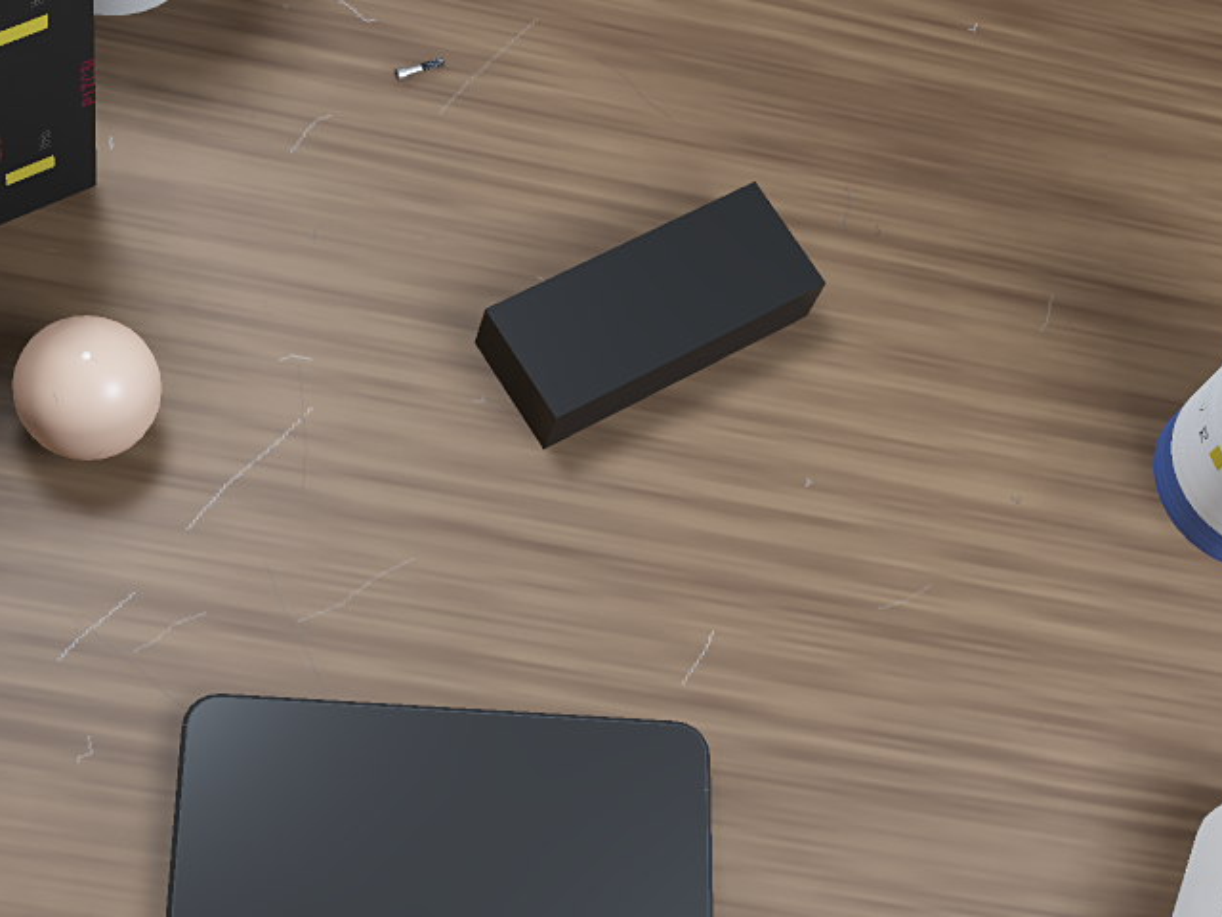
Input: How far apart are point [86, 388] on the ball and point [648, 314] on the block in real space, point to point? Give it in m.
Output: Around 0.177 metres.
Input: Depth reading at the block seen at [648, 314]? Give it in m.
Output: Around 0.723 metres.
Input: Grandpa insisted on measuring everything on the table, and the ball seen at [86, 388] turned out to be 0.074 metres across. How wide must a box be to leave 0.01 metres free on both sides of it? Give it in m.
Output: 0.094 metres.
